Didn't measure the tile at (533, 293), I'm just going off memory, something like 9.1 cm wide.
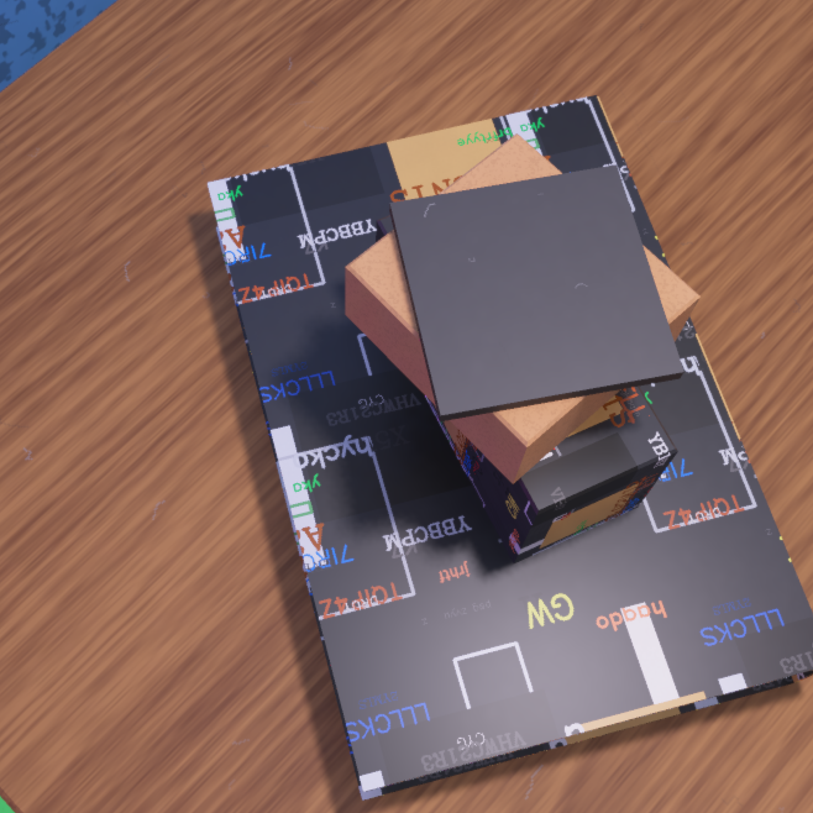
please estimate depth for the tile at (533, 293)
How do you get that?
True size ≈ 5.7 cm
Edges: (414, 312), (650, 270)
Size in the image = √((650 − 414)² + (312 − 270)²) = 240 px
Focal length ≈ 1210 px
Depth = focal length × true size ÷ size in the image = 1210 × 5.7 ÷ 240 = 28.7 cm
